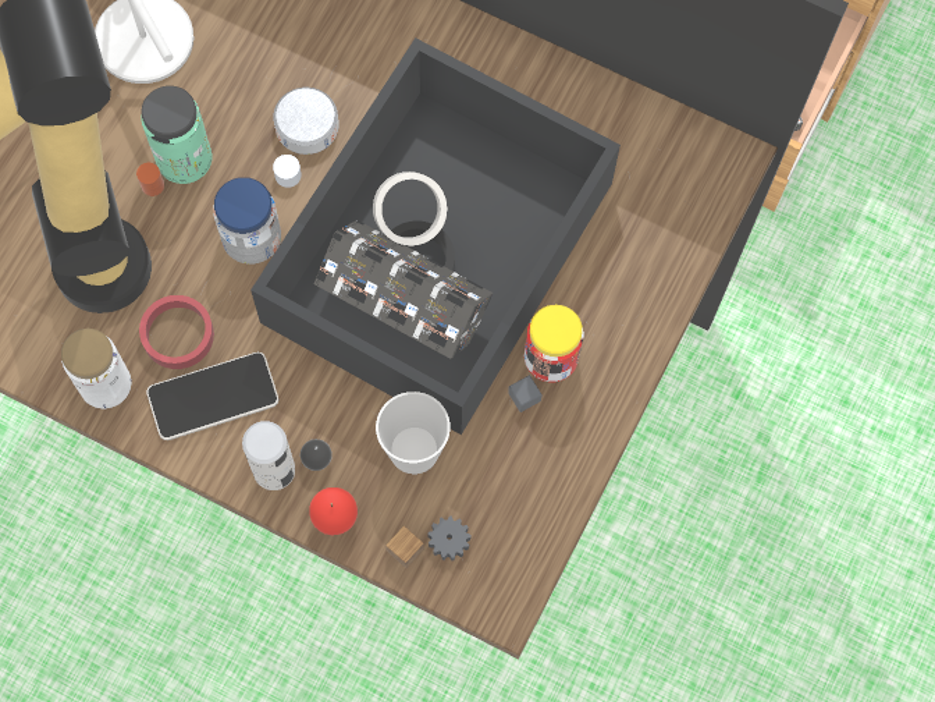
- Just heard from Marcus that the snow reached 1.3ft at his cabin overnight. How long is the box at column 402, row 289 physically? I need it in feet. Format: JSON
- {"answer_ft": 0.7}
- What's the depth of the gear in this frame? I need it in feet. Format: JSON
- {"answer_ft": 7.2}
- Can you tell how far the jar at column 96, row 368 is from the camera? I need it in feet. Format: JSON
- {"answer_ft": 7}
